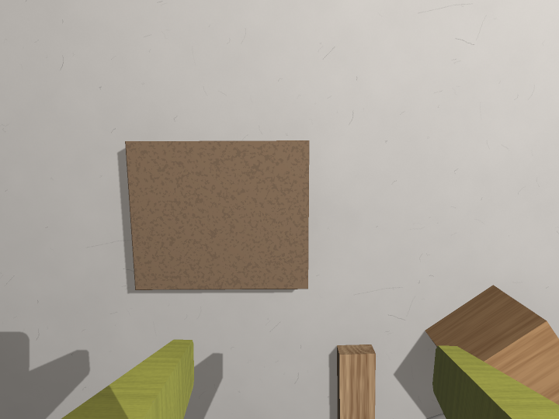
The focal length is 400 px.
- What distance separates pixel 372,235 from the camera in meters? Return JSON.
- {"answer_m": 0.291}
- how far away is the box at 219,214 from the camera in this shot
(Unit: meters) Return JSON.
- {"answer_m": 0.266}
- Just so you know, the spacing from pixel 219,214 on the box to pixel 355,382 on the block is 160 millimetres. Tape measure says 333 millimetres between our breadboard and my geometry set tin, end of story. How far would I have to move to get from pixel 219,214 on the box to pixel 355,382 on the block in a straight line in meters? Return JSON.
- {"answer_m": 0.16}
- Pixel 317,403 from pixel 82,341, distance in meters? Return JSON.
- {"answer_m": 0.187}
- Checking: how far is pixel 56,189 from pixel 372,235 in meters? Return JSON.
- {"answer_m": 0.229}
